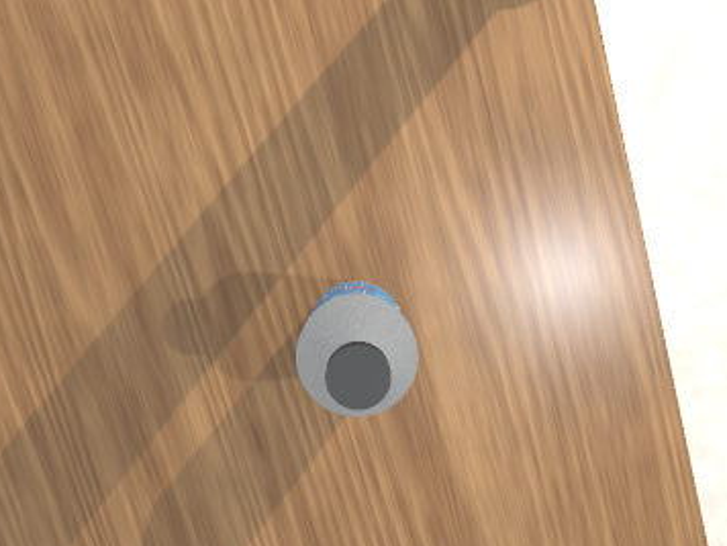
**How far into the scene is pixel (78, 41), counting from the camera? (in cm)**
Depth: 52.3 centimetres.

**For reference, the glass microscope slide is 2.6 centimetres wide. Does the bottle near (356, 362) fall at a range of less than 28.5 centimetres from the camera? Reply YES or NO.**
NO

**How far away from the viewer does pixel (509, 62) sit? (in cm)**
Somewhere near 52.7 centimetres.

